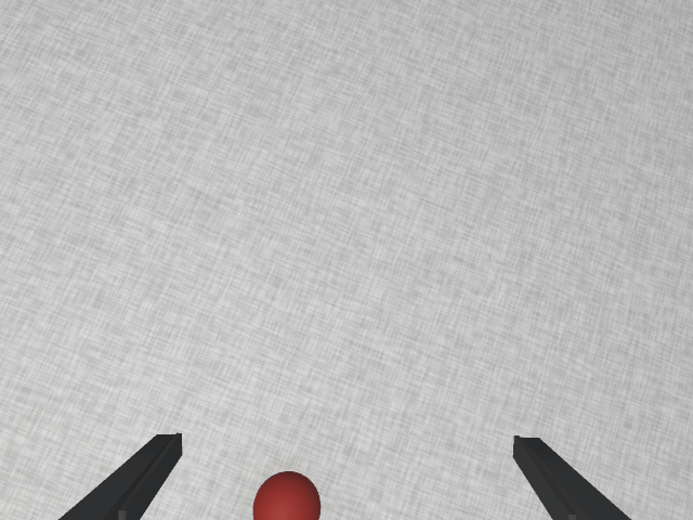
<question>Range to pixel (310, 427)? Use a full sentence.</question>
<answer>Pixel (310, 427) has a depth from the camera of 323 millimeters.</answer>
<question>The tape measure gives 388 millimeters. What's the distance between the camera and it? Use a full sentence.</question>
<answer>Measured from the camera, pixel (310, 427) is 388 millimeters away.</answer>
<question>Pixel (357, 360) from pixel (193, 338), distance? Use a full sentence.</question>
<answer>Measured in 3D, the distance from pixel (357, 360) to pixel (193, 338) is 131 millimeters.</answer>
